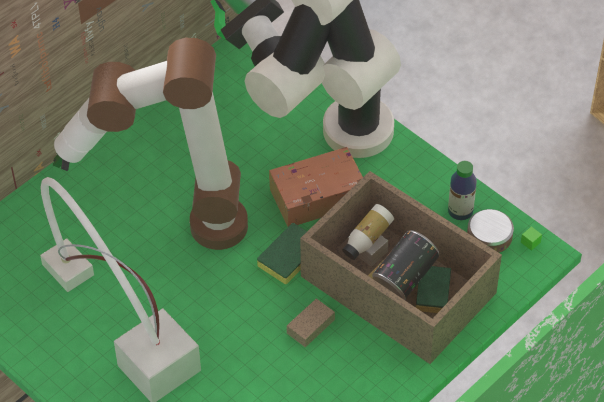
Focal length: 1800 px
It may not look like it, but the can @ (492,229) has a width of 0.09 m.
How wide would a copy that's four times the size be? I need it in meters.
Going by the figure you gave, it's 0.36 m.

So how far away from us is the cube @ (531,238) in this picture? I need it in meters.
The depth is 3.45 m.

